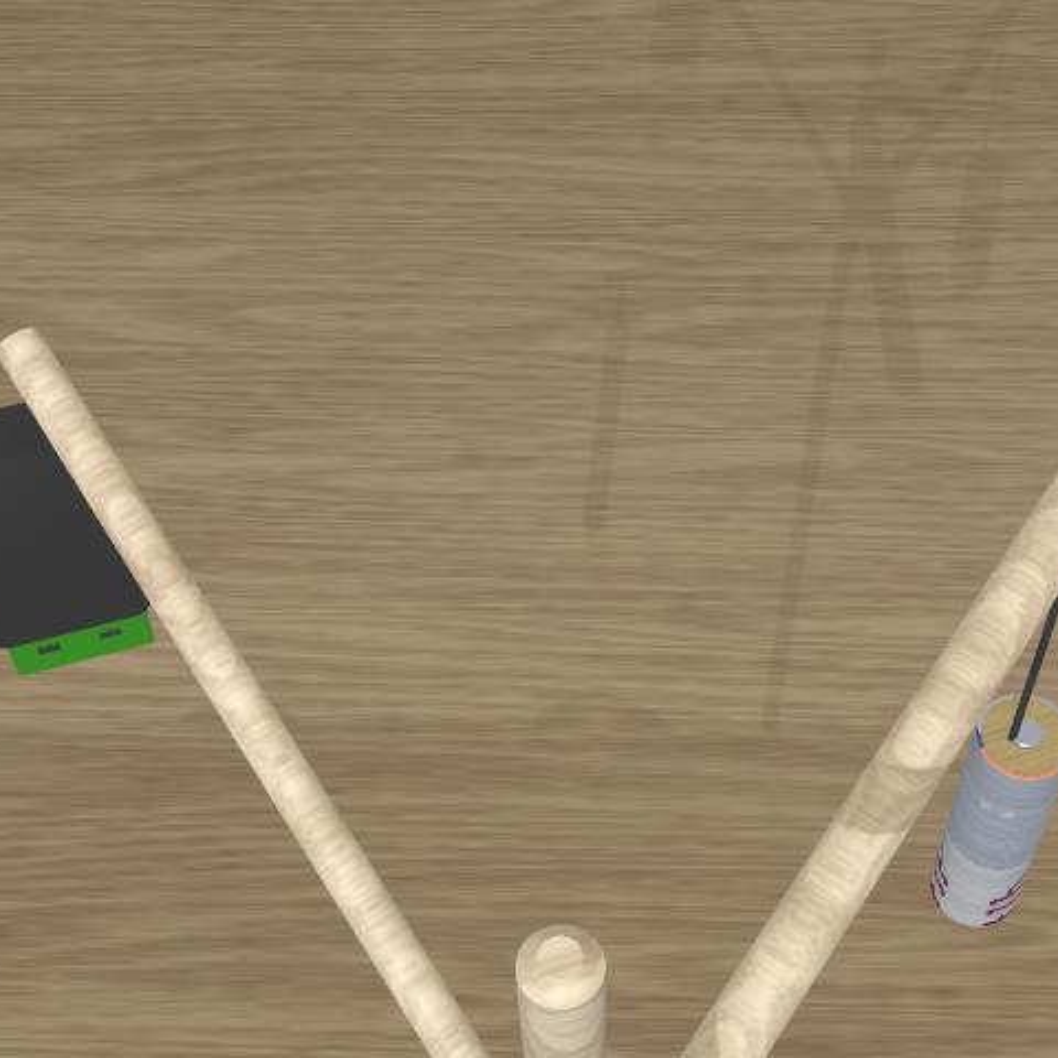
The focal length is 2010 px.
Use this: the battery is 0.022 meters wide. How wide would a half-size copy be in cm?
1.1 cm
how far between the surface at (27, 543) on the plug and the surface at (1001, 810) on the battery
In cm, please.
~24.4 cm
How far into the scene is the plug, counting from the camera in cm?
~34.5 cm
